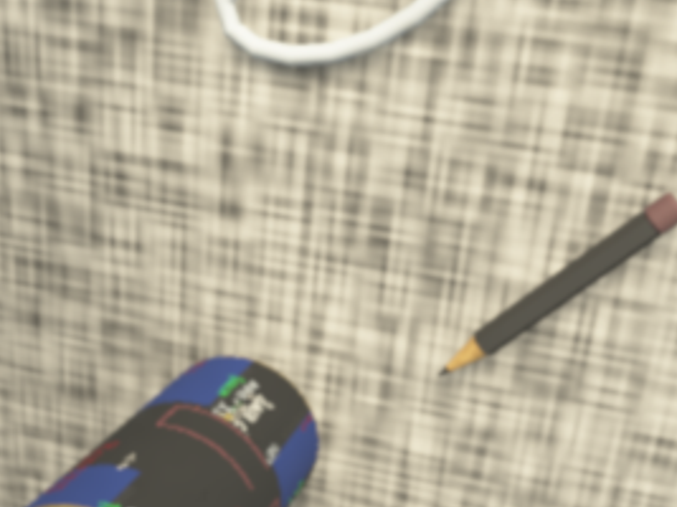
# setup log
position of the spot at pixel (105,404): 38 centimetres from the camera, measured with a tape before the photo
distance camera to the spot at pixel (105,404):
38 centimetres
